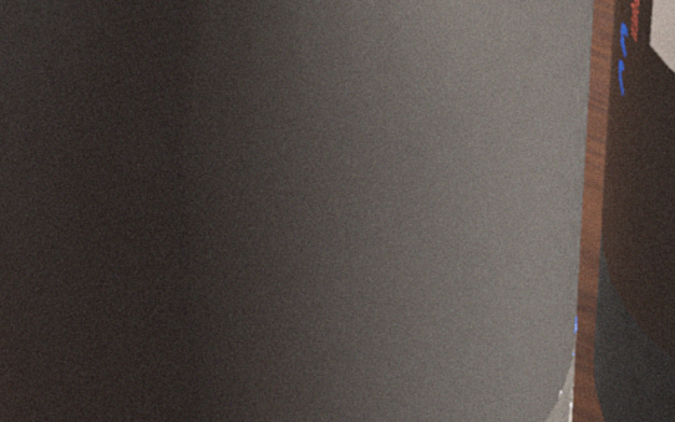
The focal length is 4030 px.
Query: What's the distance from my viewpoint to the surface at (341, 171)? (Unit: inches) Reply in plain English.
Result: The distance between the lens and the surface at (341, 171) is 19.7 in.
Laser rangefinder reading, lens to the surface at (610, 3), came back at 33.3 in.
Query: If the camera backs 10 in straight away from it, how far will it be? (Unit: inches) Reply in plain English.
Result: That would be 43.3 in.
